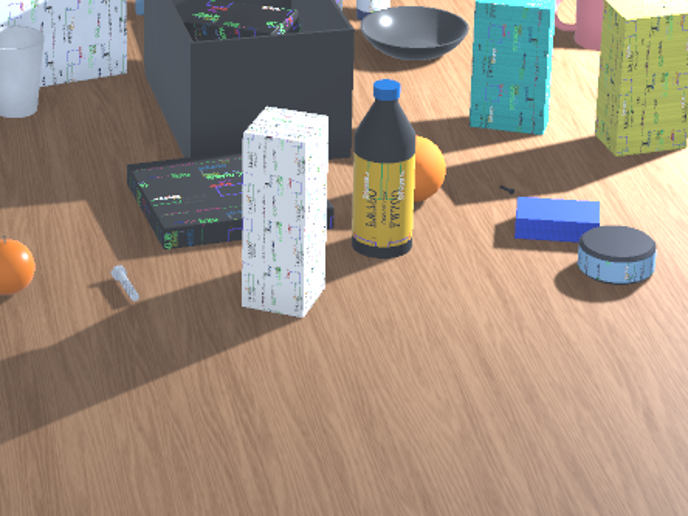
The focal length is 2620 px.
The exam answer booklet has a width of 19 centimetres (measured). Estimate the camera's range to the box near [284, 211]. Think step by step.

Physical span ≈ 9.4 cm
Edges: (242, 211), (325, 213)
Span in pixels = √((325 - 242)² + (213 - 211)²) = 83 px
Distance = focal length · physical span / span in pixels = 2620 · 9.4 / 83 = 296.7 cm
